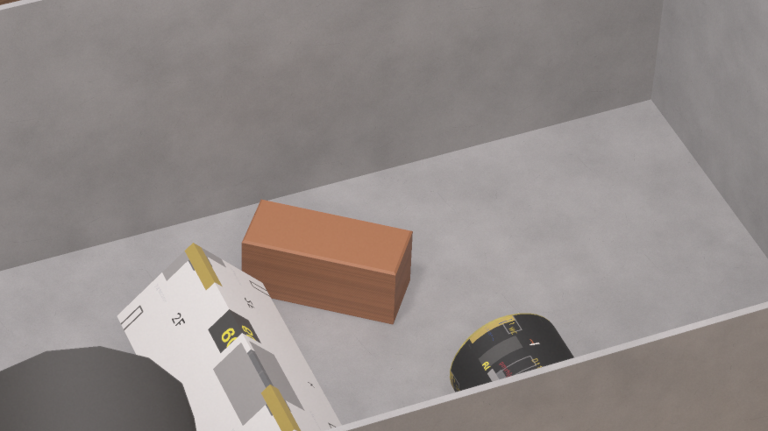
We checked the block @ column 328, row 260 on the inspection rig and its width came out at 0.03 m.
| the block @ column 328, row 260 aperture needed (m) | 0.03 |
